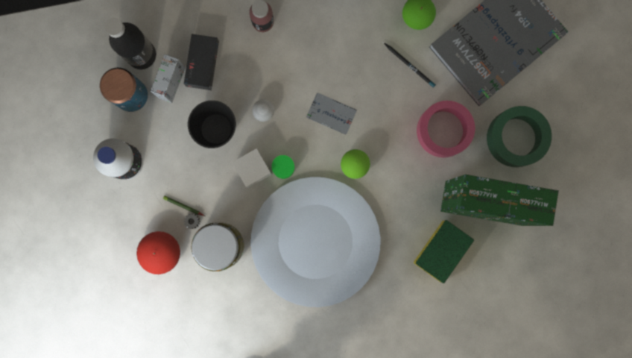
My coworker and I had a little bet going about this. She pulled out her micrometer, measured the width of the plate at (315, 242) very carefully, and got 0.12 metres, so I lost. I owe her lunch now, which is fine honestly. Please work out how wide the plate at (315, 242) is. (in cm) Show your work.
Real span = 12.0 cm (given)
Answer: 12.0 cm
